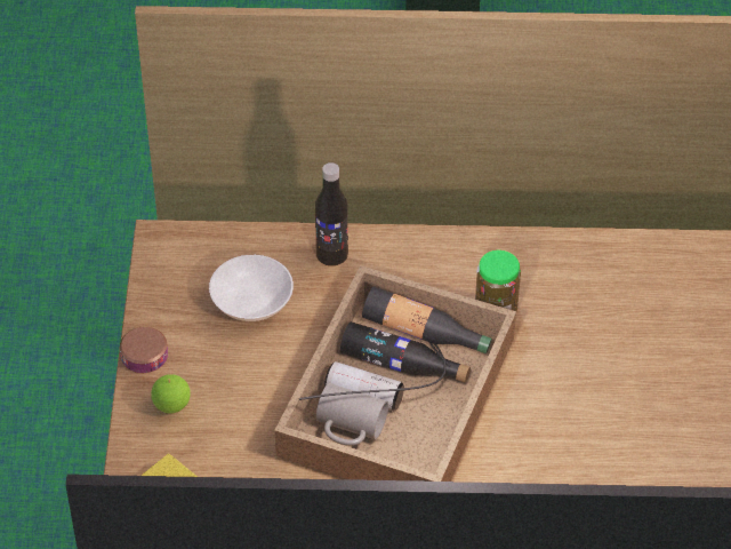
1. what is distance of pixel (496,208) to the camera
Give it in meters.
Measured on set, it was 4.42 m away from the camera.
4.42 m
